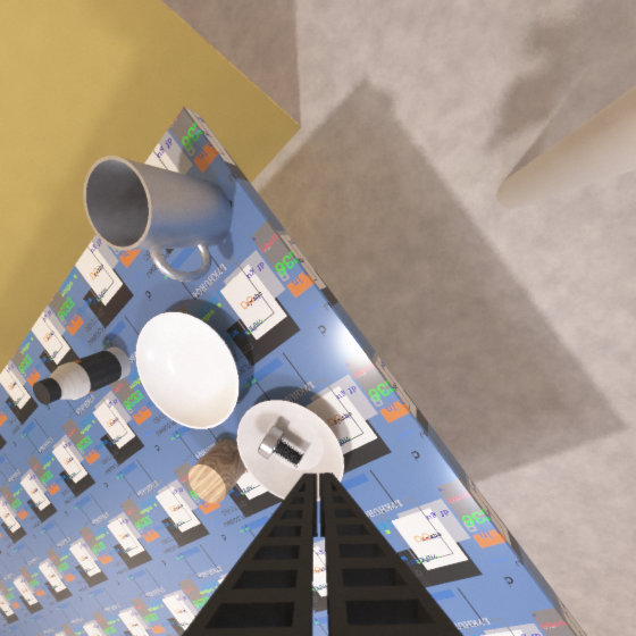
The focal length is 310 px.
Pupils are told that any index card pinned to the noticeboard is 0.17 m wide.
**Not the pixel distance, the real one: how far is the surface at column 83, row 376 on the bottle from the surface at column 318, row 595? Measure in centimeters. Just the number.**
44.9

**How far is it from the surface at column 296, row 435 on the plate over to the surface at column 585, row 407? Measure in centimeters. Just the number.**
106.1

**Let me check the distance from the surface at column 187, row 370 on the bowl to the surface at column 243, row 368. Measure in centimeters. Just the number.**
8.6

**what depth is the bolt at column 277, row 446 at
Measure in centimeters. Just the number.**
36.8

